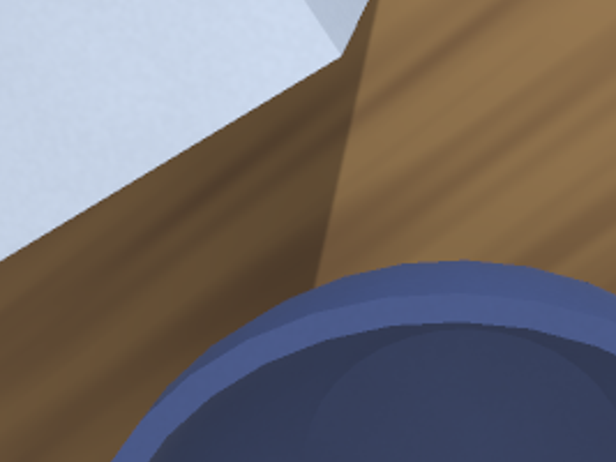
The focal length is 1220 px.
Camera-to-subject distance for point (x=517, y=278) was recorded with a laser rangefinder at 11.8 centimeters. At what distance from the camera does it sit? It's 11.8 centimeters.
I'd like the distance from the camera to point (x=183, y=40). It's 10.1 centimeters away.
